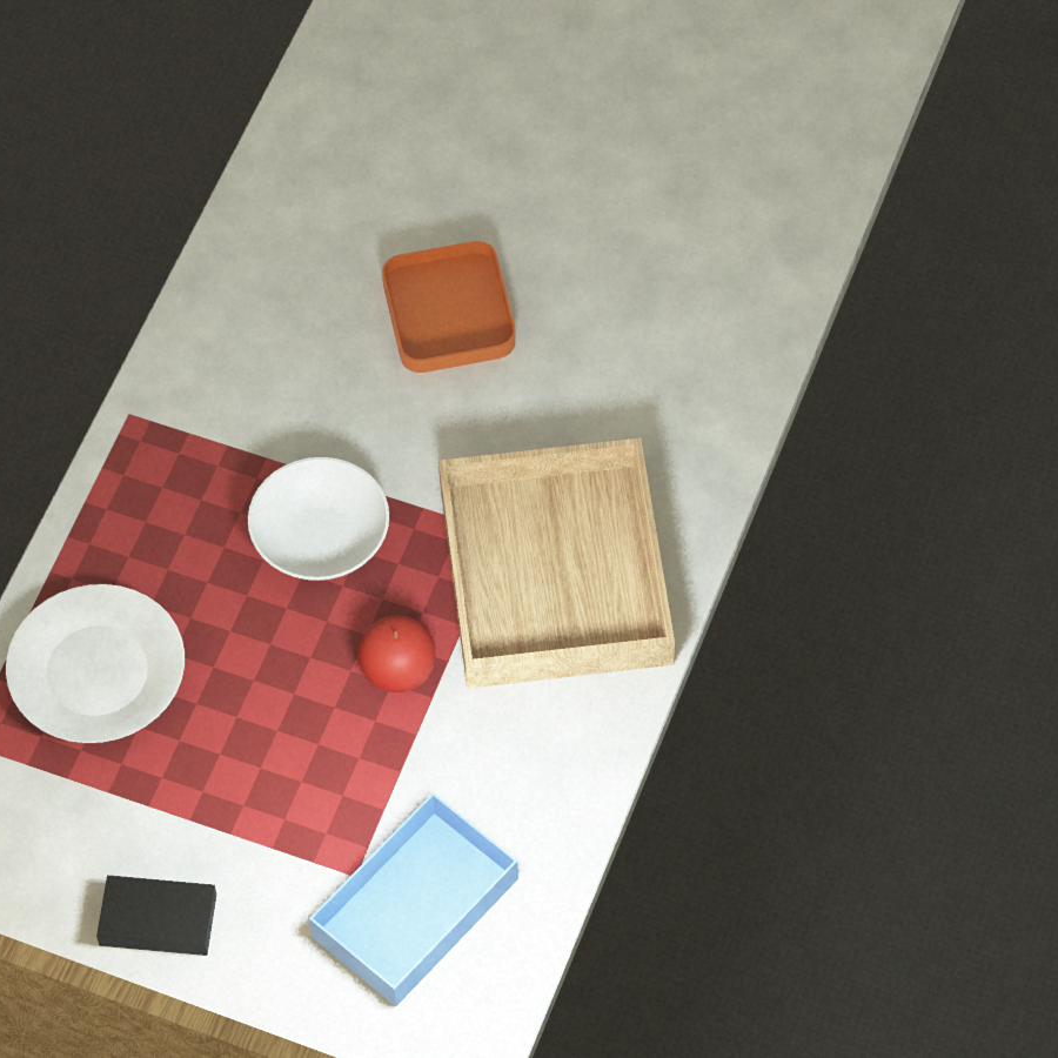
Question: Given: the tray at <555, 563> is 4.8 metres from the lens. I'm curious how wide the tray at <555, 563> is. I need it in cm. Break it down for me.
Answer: Distance = 480.0 cm (given)
Opposite edges: (451, 575), (659, 549)
Apparent span = √((659 - 451)² + (575 - 549)²) = 210 px
Focal length ≈ 3560 px
True span = distance · apparent span / focal length = 480.0 · 210 / 3560 = 28.3 cm
